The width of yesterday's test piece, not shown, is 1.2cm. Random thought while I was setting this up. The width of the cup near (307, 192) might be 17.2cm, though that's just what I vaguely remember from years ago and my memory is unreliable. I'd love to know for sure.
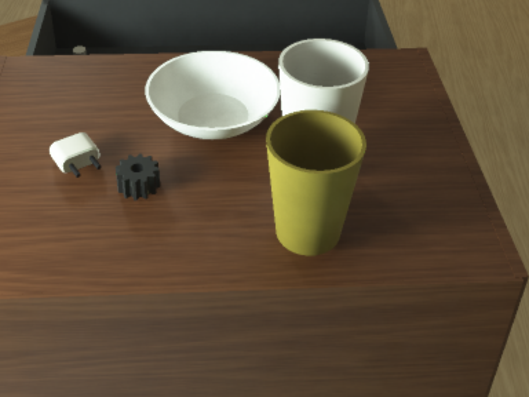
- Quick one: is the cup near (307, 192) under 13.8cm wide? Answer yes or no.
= Yes
